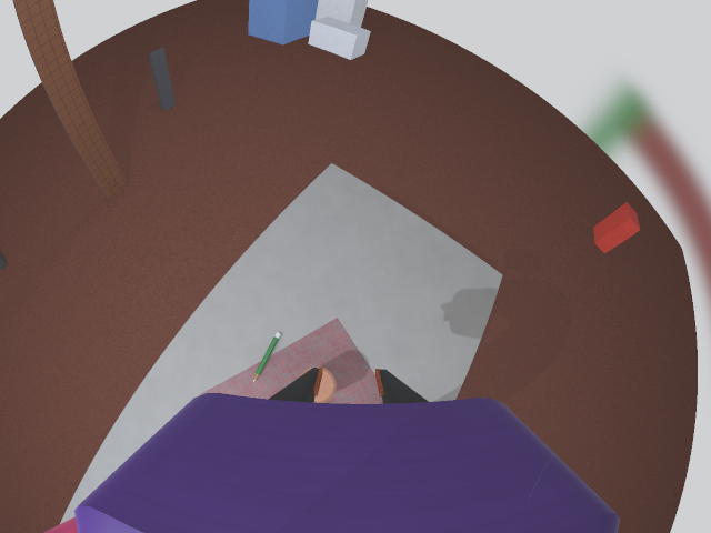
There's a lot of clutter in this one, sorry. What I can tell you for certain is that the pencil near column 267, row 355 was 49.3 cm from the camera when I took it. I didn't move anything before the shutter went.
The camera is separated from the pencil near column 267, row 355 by 49.3 cm.
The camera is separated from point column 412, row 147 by 181.5 cm.
